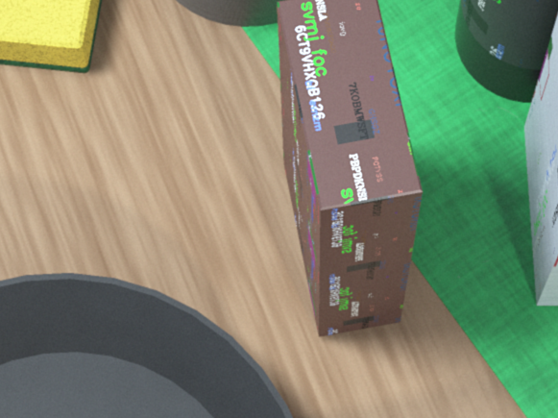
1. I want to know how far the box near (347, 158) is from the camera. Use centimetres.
The depth is 66.1 cm.
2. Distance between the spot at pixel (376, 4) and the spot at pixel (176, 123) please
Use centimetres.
roughly 20.6 cm
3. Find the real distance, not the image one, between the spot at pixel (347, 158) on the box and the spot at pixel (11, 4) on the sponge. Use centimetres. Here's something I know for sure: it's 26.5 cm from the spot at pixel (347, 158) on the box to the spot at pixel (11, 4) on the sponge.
Straight line: 26.5 cm.
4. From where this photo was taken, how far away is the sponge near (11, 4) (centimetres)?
It's 85.4 cm away.
